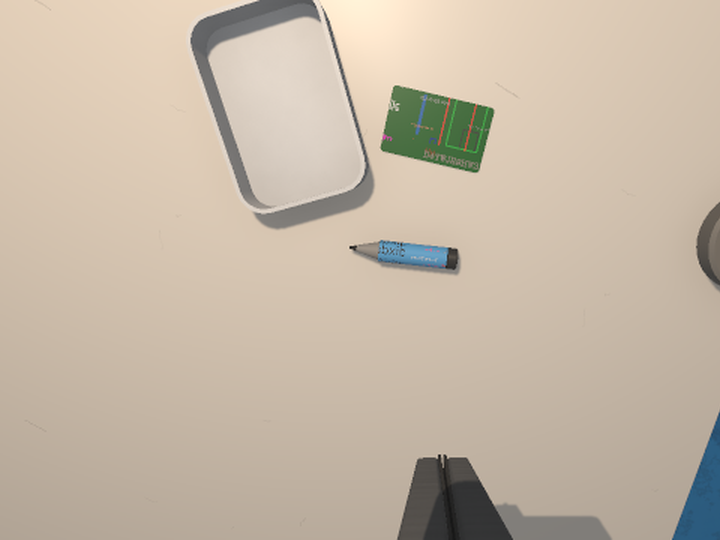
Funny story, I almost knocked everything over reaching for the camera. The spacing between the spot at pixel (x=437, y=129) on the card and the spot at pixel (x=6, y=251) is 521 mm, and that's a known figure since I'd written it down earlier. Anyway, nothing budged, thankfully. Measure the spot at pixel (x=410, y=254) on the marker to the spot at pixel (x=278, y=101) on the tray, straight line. 216 mm
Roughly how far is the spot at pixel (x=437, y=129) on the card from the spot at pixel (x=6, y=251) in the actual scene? 521 mm
